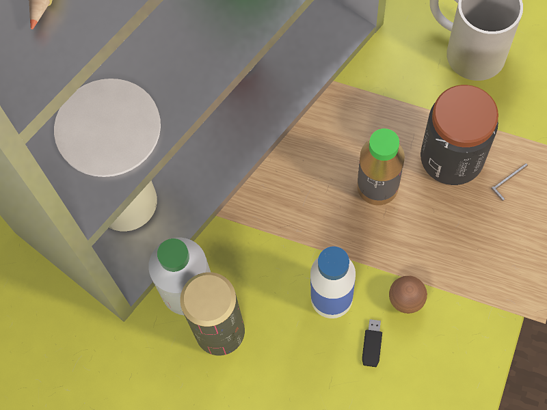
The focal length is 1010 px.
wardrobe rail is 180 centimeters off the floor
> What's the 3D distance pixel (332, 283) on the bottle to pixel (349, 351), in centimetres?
11.8
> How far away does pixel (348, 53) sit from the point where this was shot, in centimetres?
117.5
